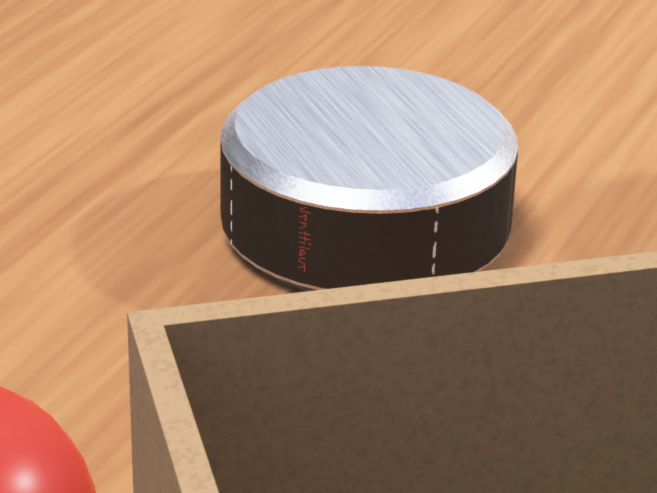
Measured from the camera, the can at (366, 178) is 0.511 m away.
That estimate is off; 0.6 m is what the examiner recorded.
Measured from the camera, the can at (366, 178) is 0.6 m away.
